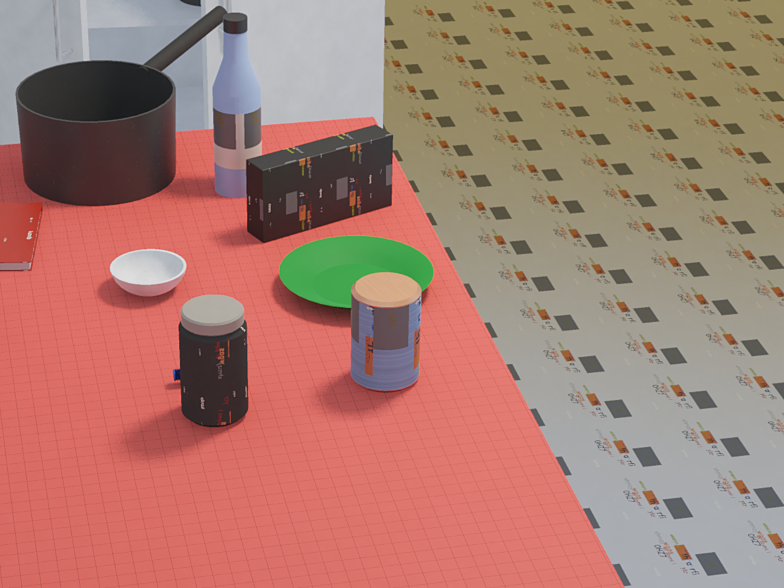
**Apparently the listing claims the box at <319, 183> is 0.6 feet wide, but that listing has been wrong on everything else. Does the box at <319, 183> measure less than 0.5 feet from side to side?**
yes

